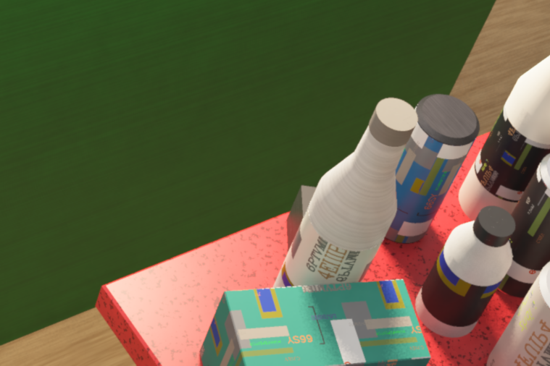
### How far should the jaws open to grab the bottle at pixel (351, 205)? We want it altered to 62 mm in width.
59 mm

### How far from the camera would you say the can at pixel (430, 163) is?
1315 mm

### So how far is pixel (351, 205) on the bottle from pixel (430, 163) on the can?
140 mm

